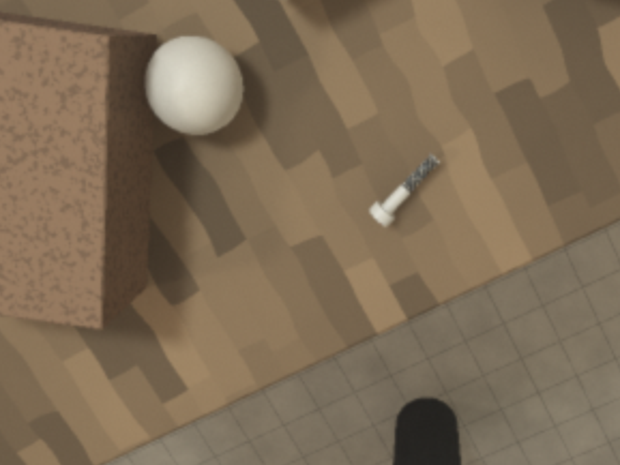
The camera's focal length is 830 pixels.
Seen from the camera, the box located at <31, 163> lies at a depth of 33.6 centimeters.
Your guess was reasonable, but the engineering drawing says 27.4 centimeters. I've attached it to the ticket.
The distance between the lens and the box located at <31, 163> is 27.4 centimeters.
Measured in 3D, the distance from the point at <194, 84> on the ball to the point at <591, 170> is 14.3 centimeters.
